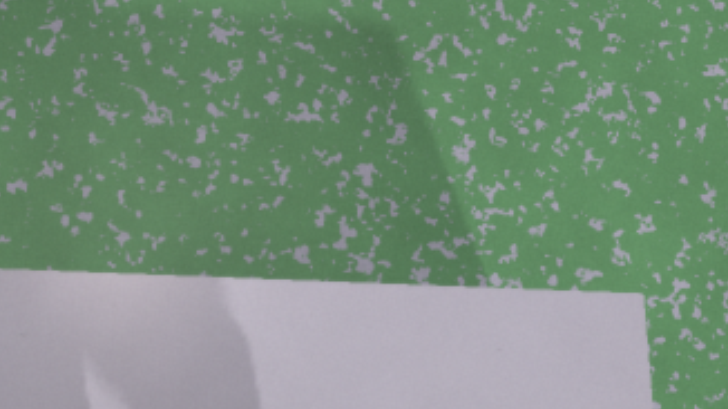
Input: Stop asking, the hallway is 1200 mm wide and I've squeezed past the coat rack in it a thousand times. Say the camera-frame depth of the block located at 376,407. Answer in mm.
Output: About 135 mm
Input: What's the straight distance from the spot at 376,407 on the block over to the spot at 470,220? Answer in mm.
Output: About 88 mm
